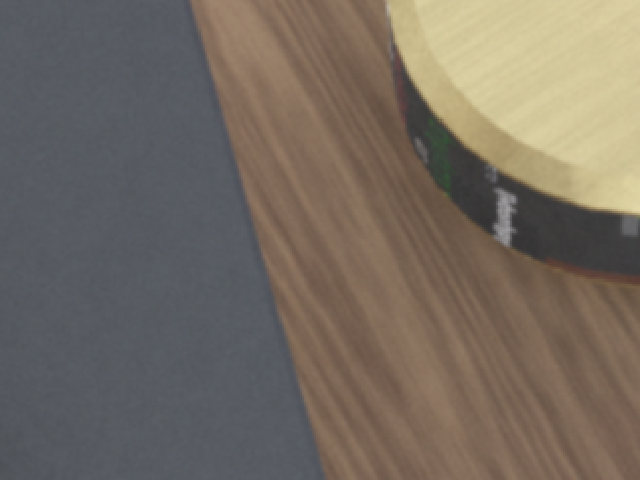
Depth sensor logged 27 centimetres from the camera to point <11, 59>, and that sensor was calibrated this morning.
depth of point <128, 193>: 26.3 centimetres
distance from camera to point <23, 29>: 27.1 centimetres
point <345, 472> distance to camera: 34.2 centimetres
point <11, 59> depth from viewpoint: 27 centimetres
